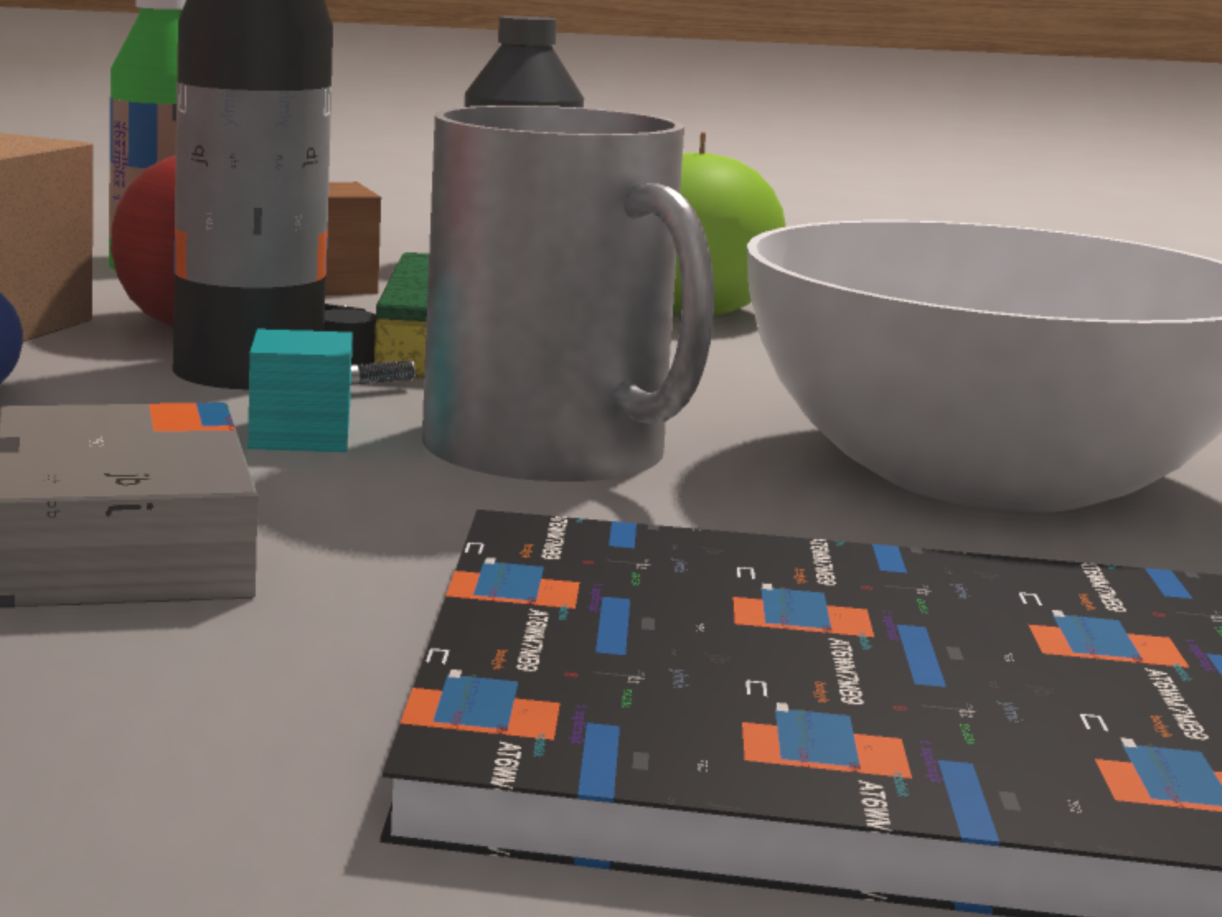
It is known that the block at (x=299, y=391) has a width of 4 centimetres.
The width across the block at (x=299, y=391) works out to 4 centimetres.
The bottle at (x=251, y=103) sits 76.6 centimetres from the camera.
